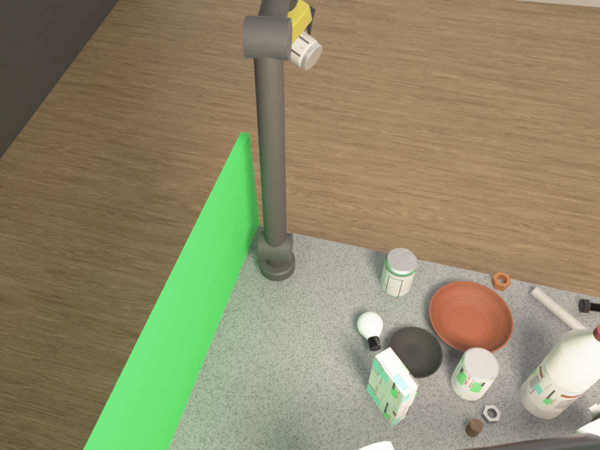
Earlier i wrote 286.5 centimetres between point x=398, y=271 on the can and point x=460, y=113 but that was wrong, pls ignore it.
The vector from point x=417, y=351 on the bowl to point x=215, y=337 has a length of 46 centimetres.
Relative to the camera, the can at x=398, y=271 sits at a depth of 119.9 centimetres.
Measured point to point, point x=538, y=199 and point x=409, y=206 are 64.6 centimetres apart.
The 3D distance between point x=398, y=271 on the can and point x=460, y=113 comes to 209 centimetres.
